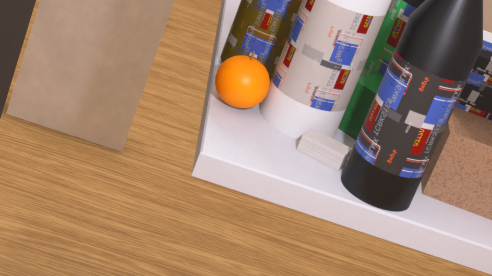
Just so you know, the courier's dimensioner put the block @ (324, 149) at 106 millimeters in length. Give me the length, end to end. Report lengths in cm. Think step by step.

True size: about 10.6 cm (as stated)
There's nothing to calculate: the length is 10.6 cm.
